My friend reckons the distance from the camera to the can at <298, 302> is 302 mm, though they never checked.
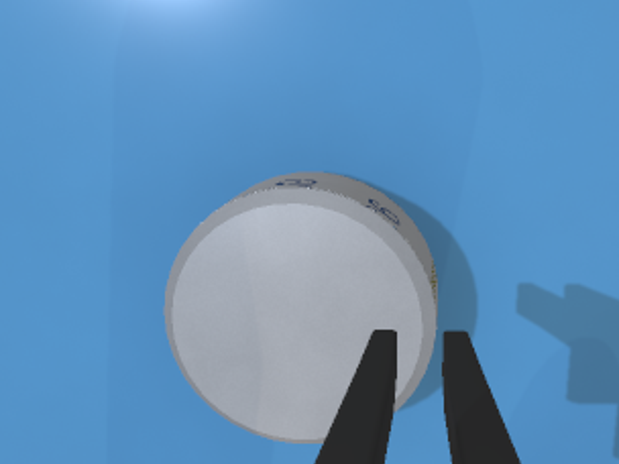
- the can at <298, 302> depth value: 221 mm
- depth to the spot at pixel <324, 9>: 231 mm
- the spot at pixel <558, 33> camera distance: 217 mm
